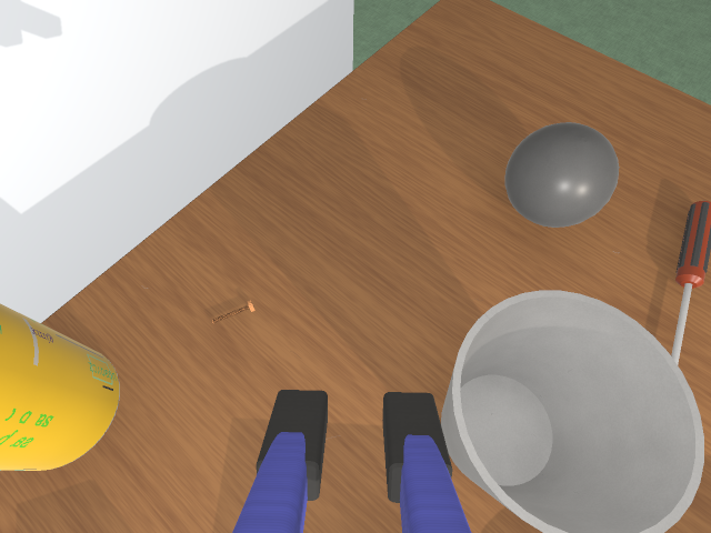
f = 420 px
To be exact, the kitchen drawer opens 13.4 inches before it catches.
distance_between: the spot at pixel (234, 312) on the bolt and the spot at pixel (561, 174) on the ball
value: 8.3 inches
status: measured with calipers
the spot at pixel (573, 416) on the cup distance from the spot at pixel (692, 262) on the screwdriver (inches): 5.5
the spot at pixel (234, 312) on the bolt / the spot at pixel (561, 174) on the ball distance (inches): 8.3
